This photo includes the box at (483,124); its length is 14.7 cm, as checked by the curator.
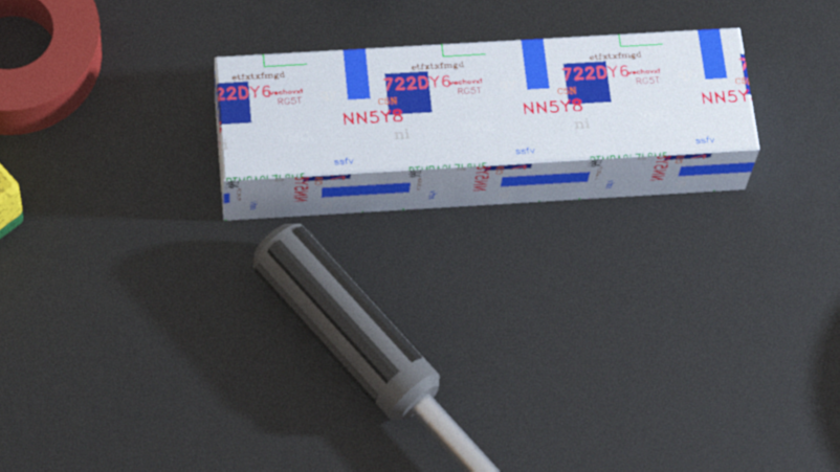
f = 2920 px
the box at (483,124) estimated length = 14.7 cm
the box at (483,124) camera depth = 79.8 cm
